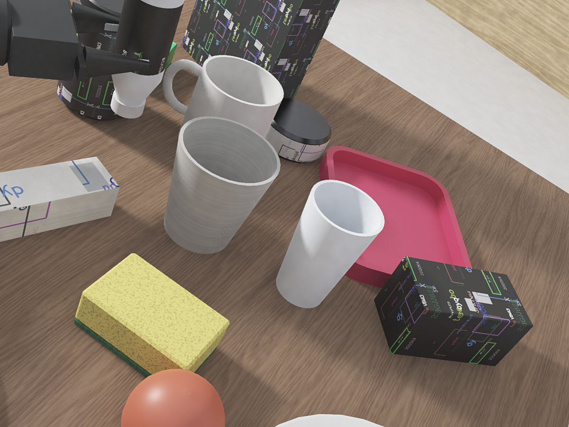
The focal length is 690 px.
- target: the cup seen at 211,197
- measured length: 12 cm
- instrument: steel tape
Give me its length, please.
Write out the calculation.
Actual size = 12.0 cm (from the question)
Answer: 12.0 cm
